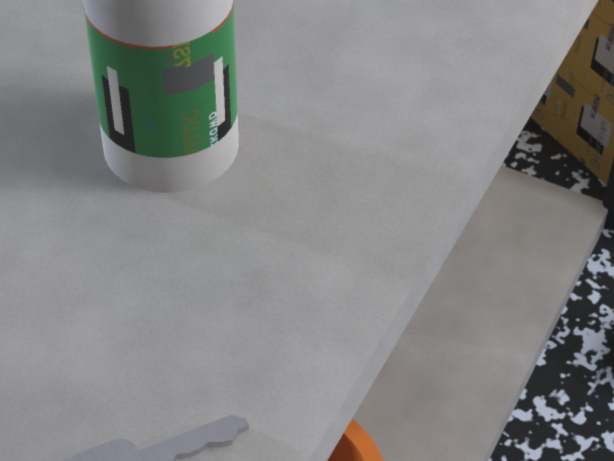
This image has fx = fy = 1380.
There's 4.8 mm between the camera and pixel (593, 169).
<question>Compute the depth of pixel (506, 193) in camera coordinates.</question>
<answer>Somewhere near 798 mm.</answer>
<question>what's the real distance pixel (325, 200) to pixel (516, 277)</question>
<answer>Looks like 354 mm.</answer>
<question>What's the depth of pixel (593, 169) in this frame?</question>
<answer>It looks closer to 831 mm, so I'd double-check that 4.8 mm.</answer>
